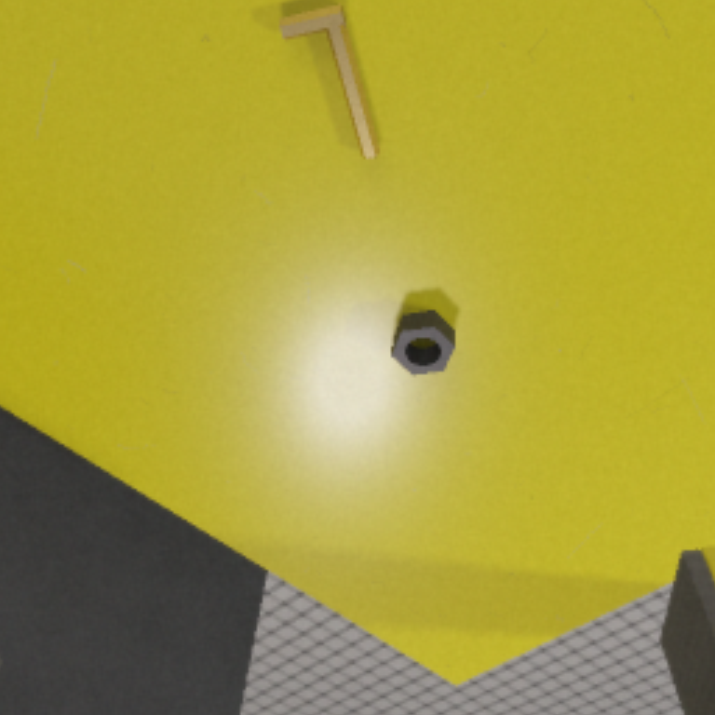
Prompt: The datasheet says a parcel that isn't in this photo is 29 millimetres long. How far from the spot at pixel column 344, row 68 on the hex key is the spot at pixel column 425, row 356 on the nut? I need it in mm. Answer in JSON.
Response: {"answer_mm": 138}

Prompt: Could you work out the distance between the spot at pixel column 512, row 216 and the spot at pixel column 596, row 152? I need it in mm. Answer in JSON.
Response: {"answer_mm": 43}

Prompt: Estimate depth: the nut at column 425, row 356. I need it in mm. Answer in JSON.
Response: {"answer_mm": 366}

